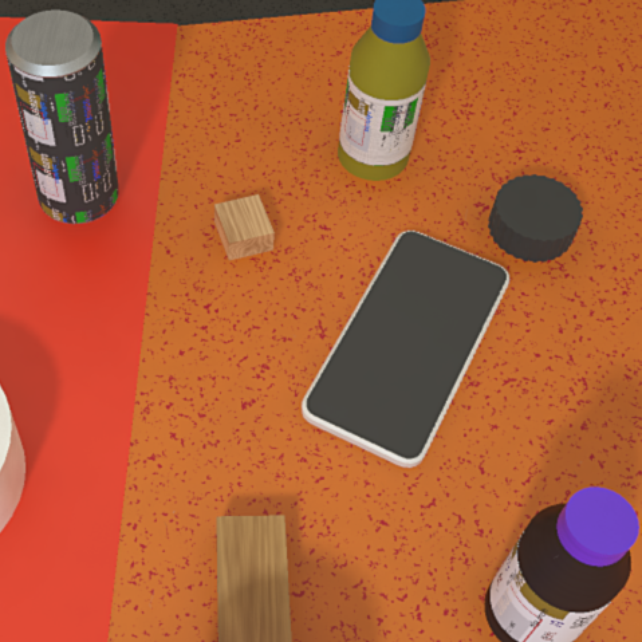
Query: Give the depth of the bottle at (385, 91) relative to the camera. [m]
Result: ~0.626 m
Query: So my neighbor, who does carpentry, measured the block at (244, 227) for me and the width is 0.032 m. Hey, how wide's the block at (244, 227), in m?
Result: 0.032 m
